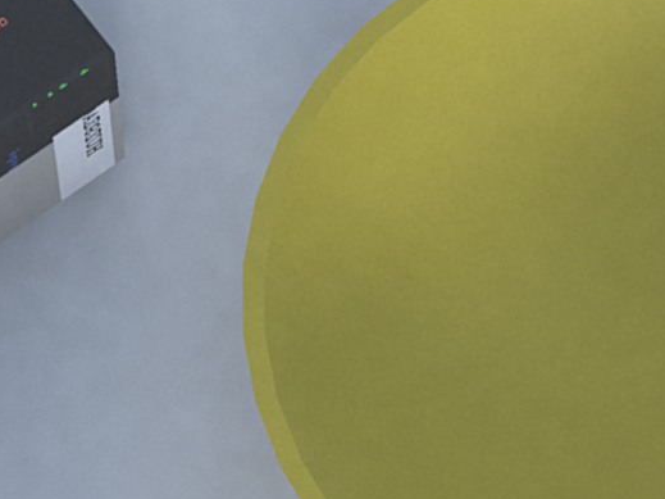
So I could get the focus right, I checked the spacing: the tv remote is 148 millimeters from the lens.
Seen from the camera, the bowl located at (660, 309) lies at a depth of 676 millimeters.
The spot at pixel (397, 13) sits 670 millimeters from the camera.
